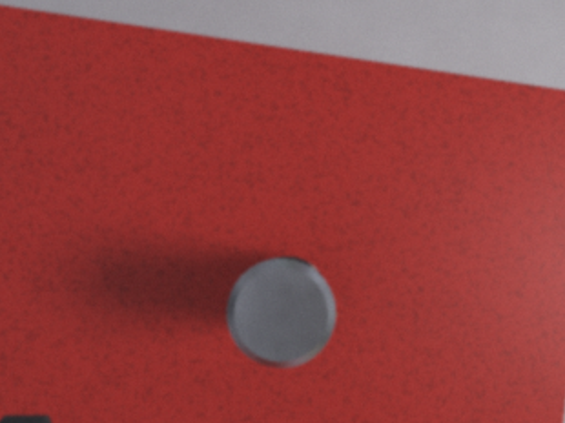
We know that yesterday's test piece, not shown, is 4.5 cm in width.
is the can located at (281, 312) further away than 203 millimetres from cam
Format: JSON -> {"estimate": true}
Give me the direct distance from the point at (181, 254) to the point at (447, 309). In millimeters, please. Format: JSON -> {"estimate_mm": 198}
